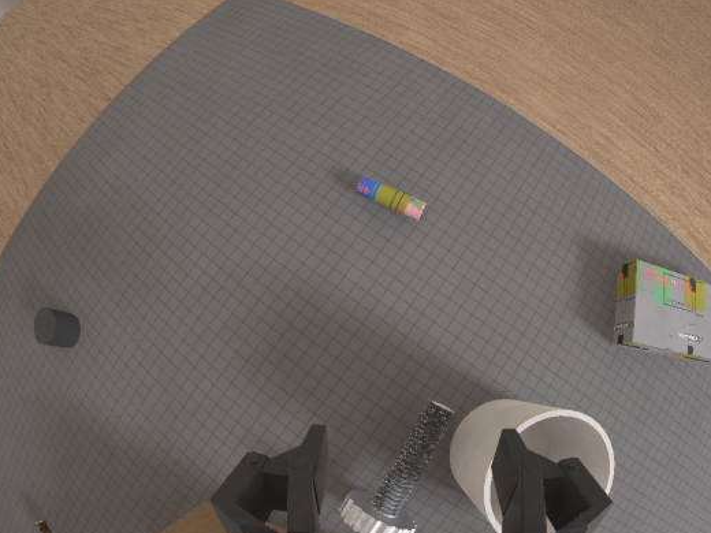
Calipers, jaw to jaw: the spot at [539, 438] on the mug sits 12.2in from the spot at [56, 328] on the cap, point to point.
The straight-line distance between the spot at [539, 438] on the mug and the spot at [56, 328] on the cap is 12.2in.
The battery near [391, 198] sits 8.8in from the camera.
